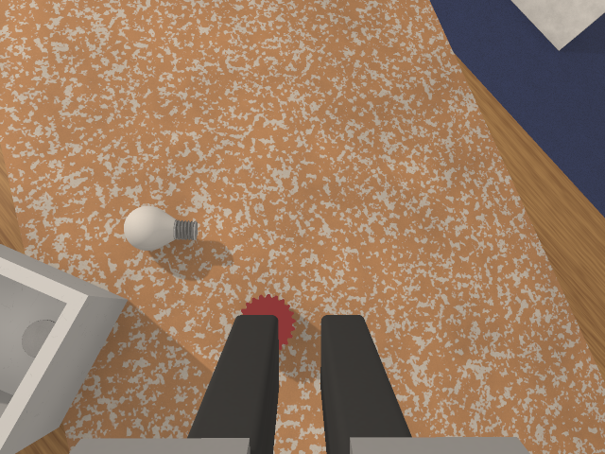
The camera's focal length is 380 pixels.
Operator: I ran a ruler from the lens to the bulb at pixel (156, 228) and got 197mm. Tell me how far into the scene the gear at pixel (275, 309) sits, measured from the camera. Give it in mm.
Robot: The depth is 199mm.
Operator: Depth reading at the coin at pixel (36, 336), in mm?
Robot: 195mm from the camera.
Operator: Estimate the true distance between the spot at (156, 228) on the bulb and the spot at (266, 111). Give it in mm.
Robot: I get 102mm.
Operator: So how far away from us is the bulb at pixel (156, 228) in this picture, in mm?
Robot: It's 197mm away.
